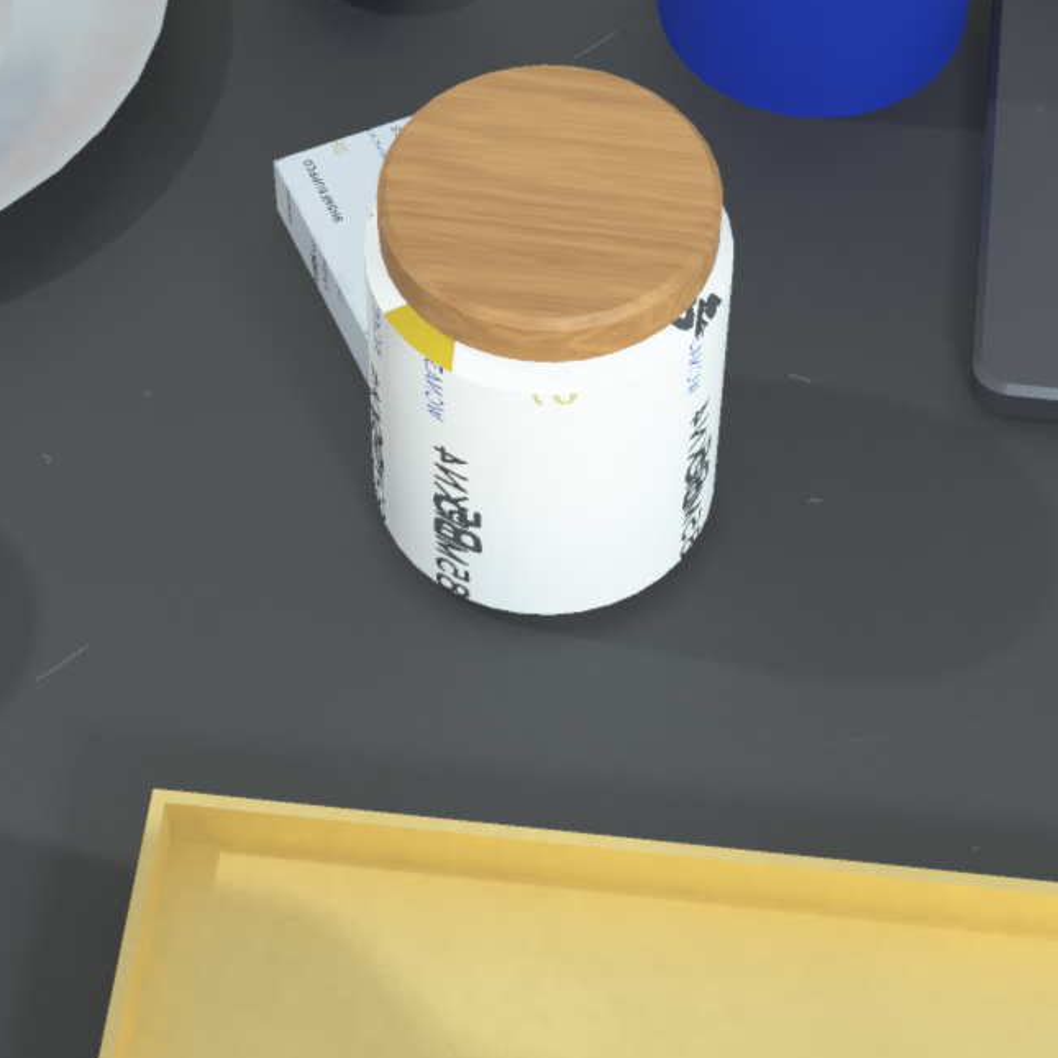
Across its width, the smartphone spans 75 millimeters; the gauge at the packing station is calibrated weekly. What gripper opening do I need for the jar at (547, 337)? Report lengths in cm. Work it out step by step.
Depth ≈ 78.1 cm
Opposite edges: (368, 340), (725, 340)
Size in pixels = 725 - 368 = 357 px
Focal length ≈ 3530 px
Physical size = depth * size in pixels / focal length = 78.1 * 357 / 3530 = 7.9 cm
